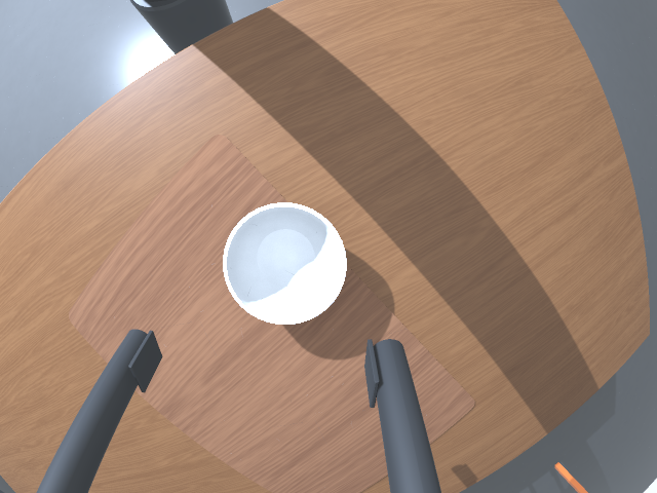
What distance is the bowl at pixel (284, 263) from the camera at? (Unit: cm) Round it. Approximately 28 cm
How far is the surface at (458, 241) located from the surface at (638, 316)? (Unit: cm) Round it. Approximately 39 cm
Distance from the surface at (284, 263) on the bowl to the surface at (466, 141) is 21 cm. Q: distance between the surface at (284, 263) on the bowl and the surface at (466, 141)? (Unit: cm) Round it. 21 cm
